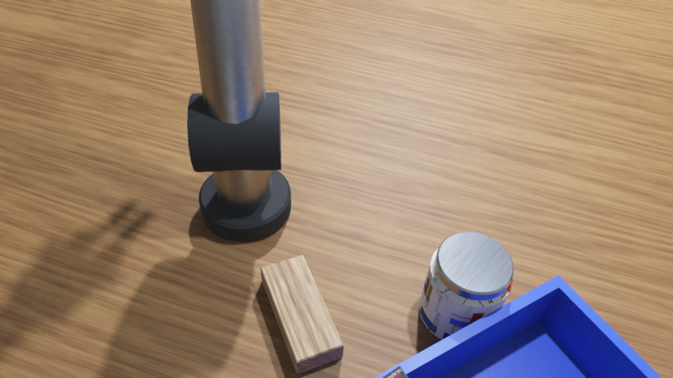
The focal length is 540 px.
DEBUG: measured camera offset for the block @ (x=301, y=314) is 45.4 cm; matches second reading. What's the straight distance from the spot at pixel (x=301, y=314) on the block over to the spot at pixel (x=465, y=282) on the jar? approx. 13.8 cm
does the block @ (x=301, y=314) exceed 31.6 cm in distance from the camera yes
